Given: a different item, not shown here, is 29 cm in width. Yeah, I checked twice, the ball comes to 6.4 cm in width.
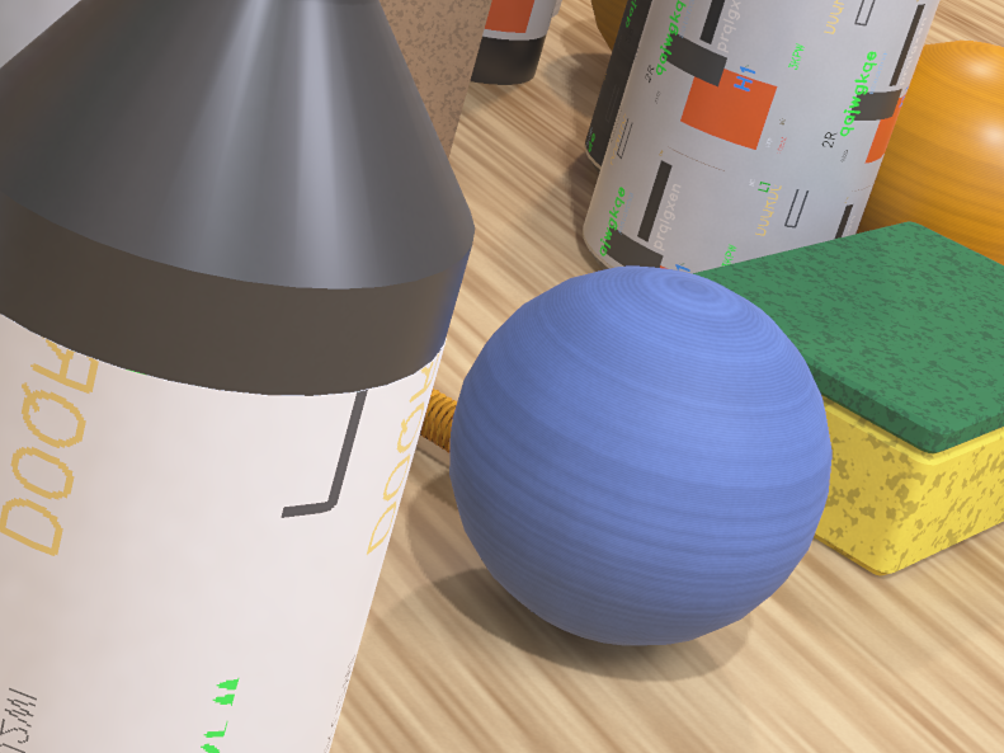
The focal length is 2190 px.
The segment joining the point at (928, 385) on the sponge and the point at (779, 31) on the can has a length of 10.4 cm.
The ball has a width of 6.4 cm.
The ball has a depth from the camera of 35.1 cm.
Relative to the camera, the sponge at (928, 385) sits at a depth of 44 cm.
